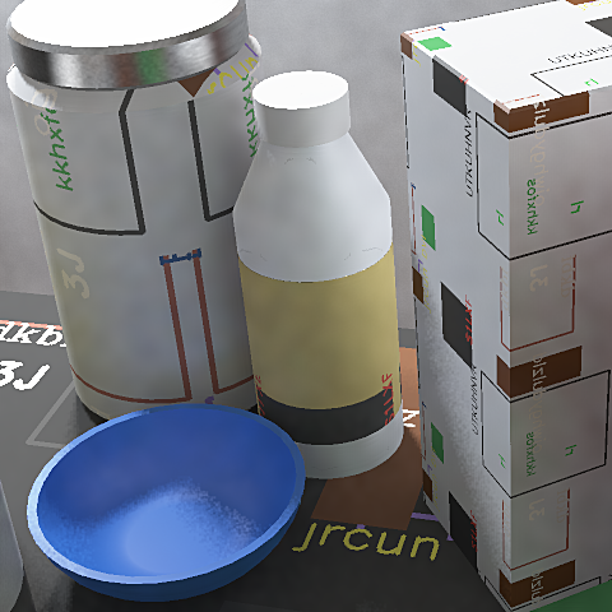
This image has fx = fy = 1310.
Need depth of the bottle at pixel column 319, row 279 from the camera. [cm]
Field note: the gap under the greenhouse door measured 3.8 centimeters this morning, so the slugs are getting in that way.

41.9 centimeters.

